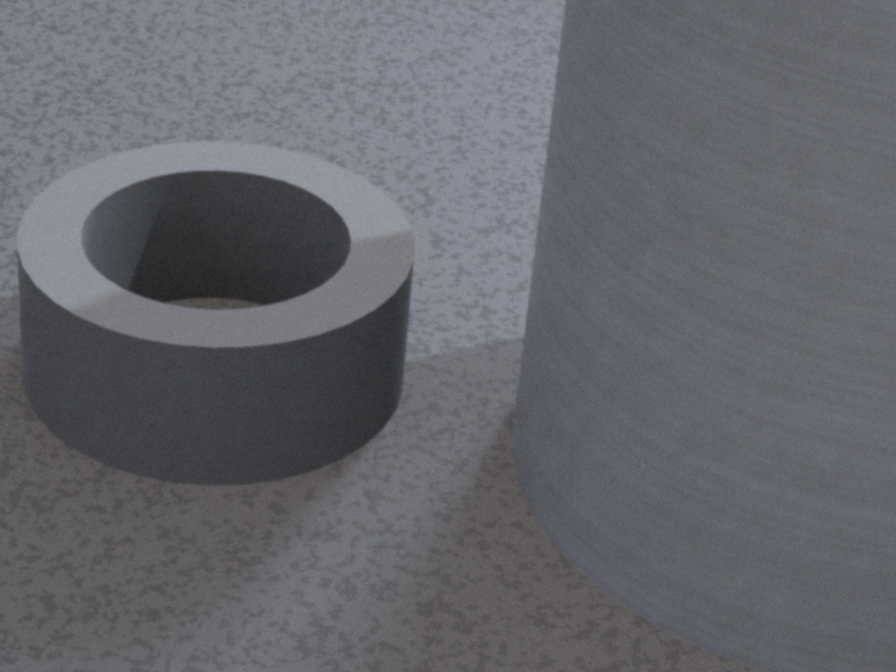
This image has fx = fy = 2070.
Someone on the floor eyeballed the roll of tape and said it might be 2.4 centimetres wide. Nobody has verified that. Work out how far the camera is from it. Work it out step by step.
Real size ≈ 4.5 cm
Endpoints: (20, 313), (409, 313)
Size in pixels = 409 - 20 = 389 px
Depth = focal length · real size / size in pixels = 2070 · 4.5 / 389 = 23.9 cm
